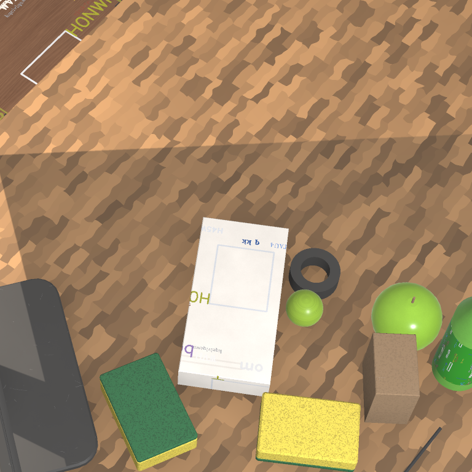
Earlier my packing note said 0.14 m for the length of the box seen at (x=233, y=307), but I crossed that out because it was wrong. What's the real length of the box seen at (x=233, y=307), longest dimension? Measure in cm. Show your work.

Distance ≈ 131.9 cm
Endpoints: (222, 390), (245, 222)
Apparent span = √((245 - 222)² + (390 - 222)²) = 170 px
Focal length ≈ 1240 px
Real span = distance × apparent span / focal length = 131.9 × 170 / 1240 = 18.1 cm
